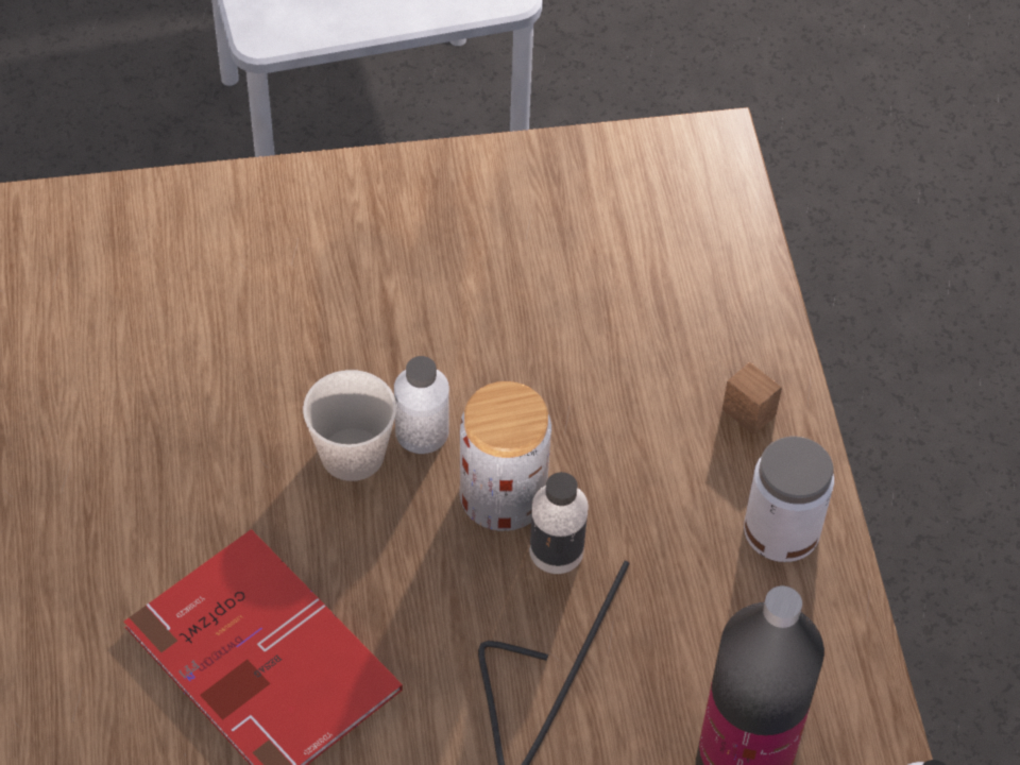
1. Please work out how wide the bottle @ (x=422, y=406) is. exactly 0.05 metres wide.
0.05 metres.
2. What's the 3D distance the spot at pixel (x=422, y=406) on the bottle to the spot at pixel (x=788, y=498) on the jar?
About 0.36 metres.
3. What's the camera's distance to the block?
About 2.2 metres.
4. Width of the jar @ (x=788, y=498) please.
About 0.07 metres.
